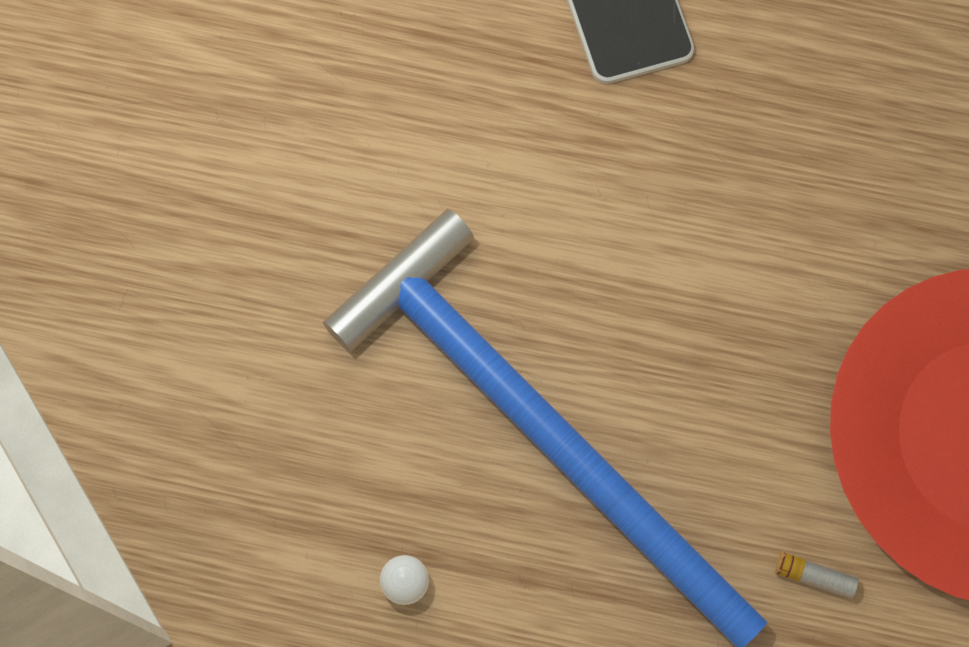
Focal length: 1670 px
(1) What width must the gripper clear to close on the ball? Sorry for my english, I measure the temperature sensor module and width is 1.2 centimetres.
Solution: About 2.9 centimetres.
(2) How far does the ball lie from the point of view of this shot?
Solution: About 101.8 centimetres.
